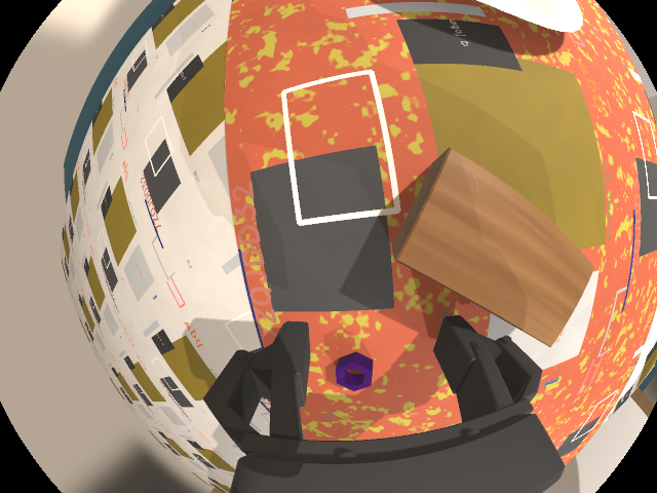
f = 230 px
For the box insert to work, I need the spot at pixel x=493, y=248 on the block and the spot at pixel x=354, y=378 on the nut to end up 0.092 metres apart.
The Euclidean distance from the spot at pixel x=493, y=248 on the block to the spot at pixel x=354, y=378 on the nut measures 0.099 metres.
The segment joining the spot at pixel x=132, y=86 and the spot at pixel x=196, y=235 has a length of 0.205 metres.
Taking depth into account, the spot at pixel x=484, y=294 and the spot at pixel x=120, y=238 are 0.282 metres apart.
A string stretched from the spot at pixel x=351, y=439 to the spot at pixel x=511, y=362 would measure 0.135 metres.
